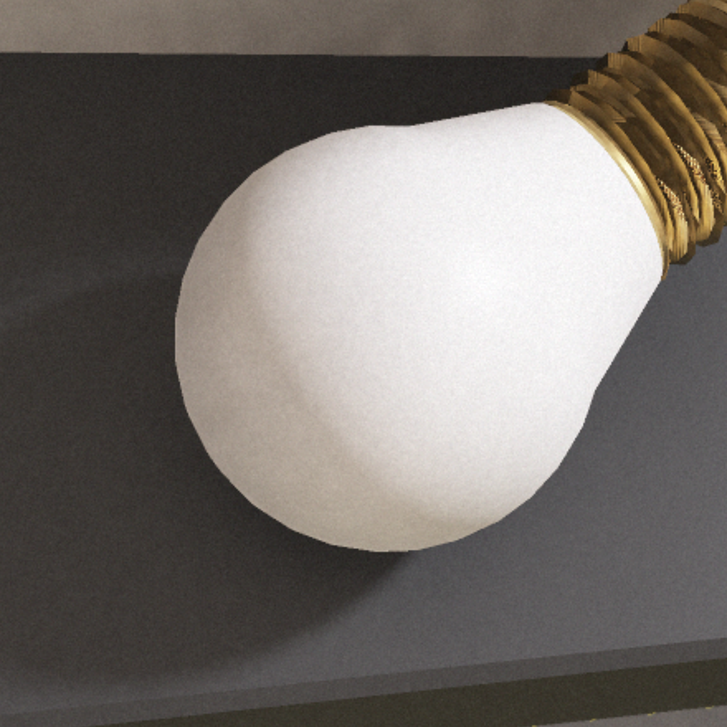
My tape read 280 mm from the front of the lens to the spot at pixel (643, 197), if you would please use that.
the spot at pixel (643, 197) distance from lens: 280 mm.
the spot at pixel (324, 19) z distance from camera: 316 mm.
